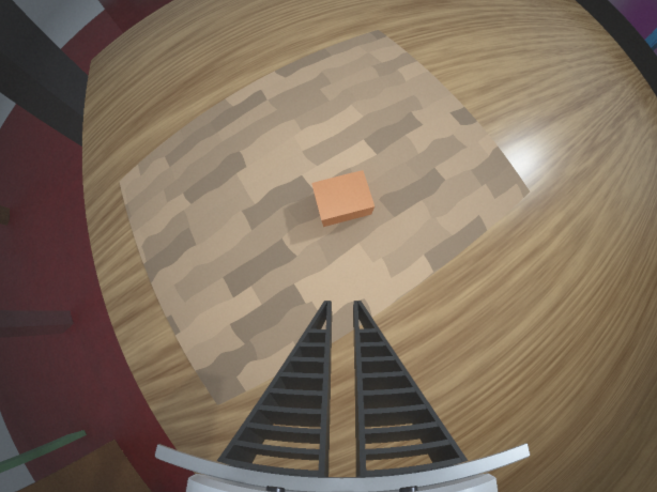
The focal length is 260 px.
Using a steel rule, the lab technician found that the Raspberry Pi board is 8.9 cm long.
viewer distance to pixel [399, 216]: 22.1 cm
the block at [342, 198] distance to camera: 20.2 cm
